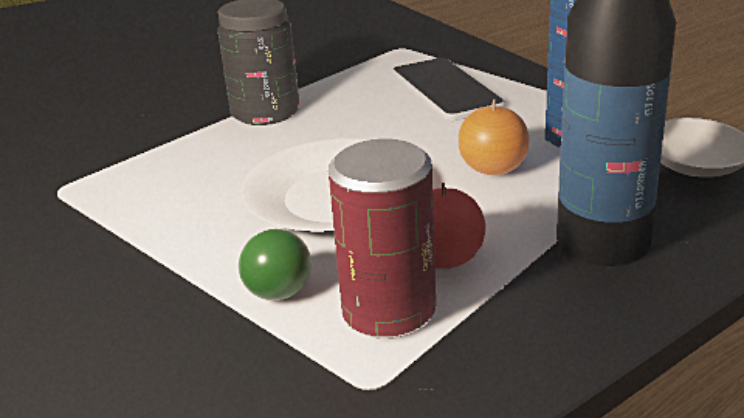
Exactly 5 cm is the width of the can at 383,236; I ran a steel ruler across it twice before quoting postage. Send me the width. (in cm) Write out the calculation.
Physical span ≈ 5.0 cm (given)
There's nothing to calculate: the width is 5.0 cm.
